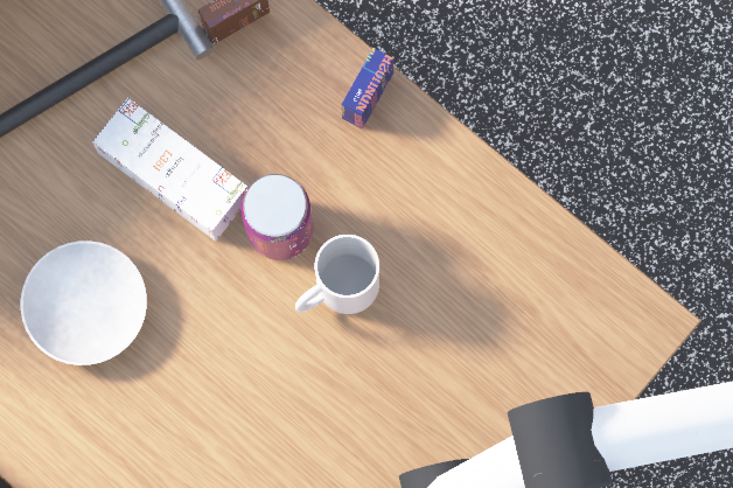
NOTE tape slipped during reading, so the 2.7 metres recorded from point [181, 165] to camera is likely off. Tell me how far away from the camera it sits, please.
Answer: 2.8 metres
